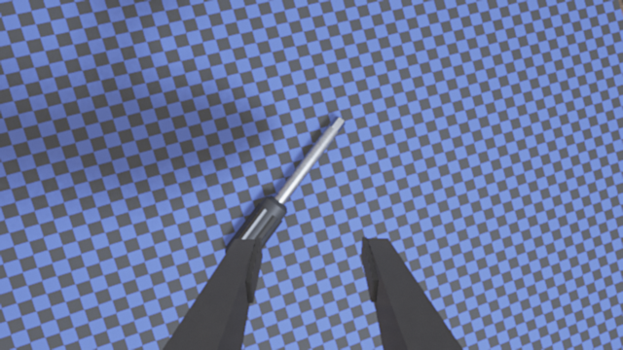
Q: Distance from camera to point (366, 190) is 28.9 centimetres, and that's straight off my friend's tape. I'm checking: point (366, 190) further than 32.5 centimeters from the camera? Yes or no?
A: no
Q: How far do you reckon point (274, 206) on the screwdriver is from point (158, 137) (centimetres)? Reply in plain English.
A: It comes to 11.1 centimeters.
